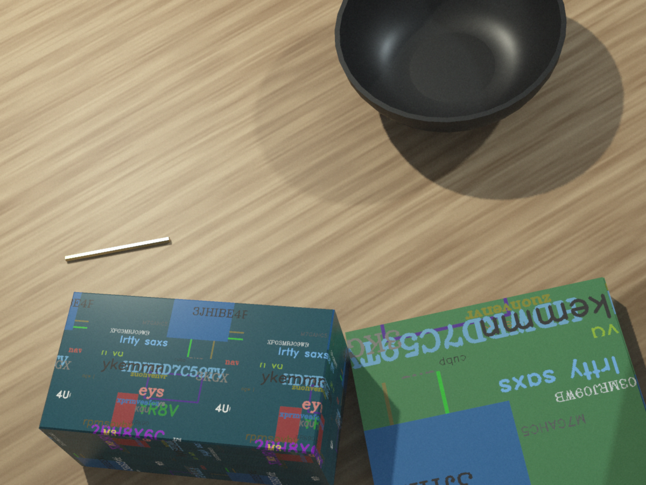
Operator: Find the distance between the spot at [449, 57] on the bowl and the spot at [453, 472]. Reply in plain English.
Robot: About 262 millimetres.
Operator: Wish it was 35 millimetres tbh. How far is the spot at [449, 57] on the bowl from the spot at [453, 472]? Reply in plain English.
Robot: It's about 262 millimetres.
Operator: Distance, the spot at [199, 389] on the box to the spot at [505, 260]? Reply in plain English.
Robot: The distance is about 189 millimetres.
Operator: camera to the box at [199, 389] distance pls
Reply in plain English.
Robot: Somewhere near 550 millimetres.
